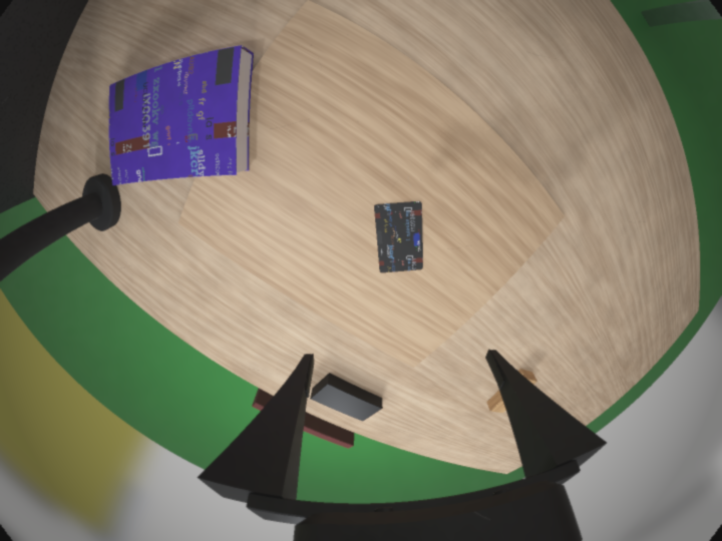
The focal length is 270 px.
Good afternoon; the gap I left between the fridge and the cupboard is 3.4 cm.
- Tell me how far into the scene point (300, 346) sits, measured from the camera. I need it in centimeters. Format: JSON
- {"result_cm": 39.9}
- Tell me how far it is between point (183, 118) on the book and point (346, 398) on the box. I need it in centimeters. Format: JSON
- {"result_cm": 45.4}
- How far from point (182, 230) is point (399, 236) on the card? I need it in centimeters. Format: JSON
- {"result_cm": 28.9}
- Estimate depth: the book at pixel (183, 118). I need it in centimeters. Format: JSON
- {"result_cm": 21.9}
